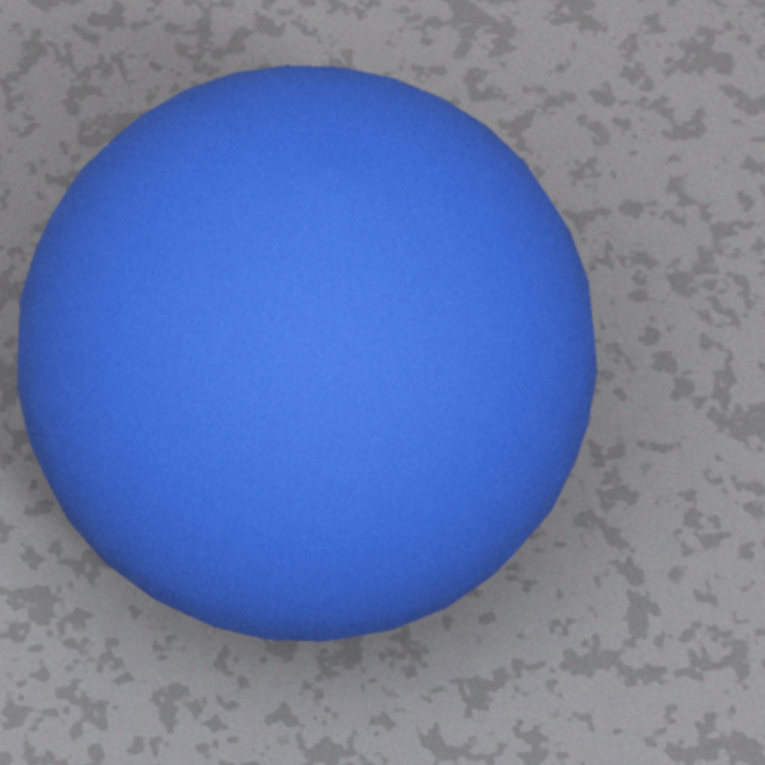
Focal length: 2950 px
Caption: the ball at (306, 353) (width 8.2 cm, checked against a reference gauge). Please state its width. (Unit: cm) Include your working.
Actual size = 8.2 cm (from the question)
Answer: 8.2 cm
